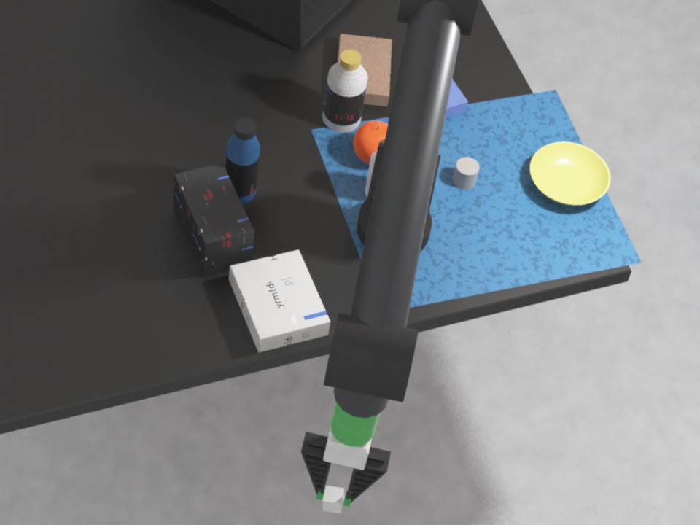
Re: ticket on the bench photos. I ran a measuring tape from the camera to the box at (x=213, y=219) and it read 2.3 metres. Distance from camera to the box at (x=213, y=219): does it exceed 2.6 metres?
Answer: no
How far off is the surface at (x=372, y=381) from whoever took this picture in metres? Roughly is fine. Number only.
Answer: 1.8
